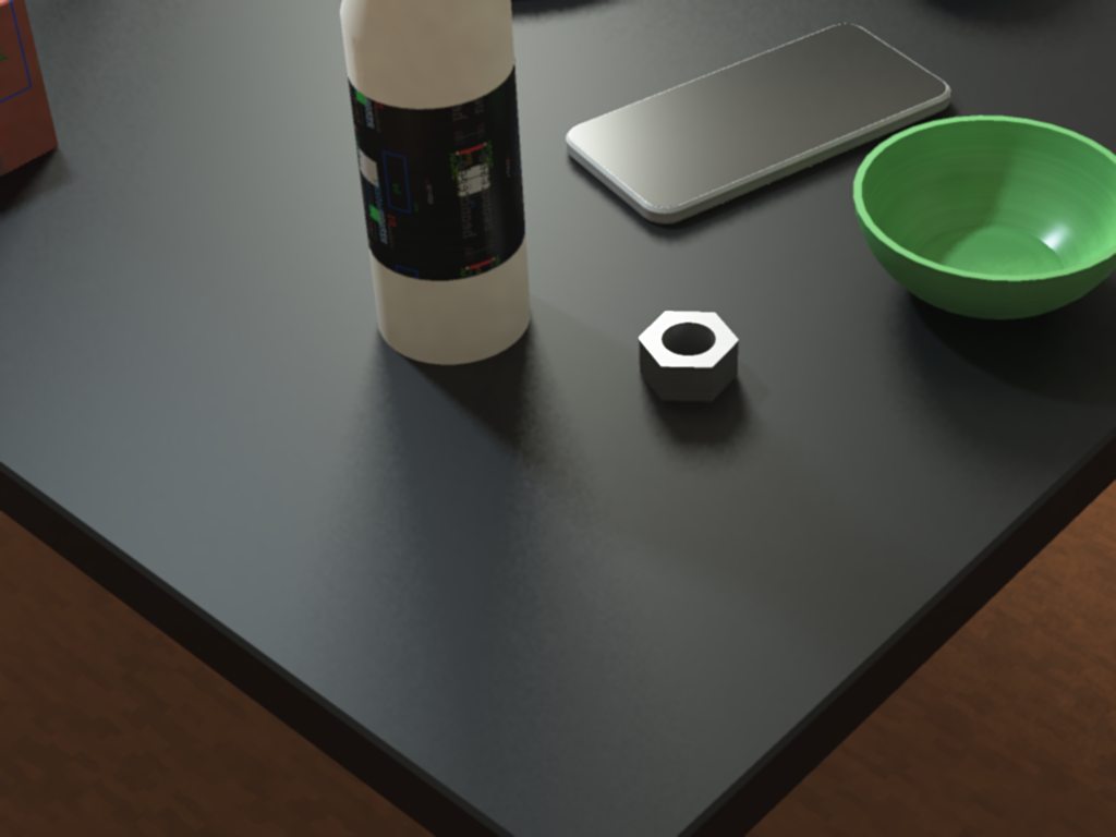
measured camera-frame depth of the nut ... 785 mm.
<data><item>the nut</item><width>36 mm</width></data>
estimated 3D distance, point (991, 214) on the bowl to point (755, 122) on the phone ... 115 mm.
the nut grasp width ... 36 mm.
